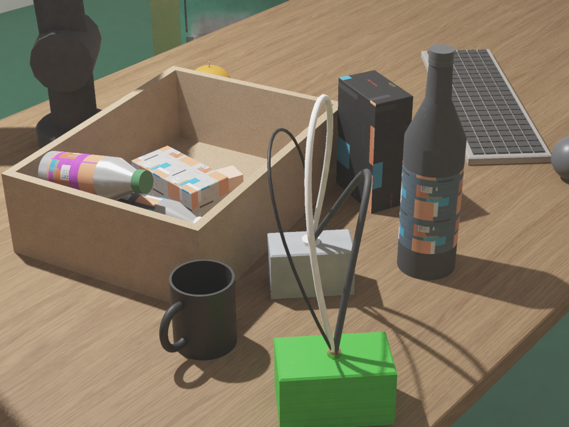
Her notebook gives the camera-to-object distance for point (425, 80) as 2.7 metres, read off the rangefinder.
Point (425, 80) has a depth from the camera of 2.7 metres.
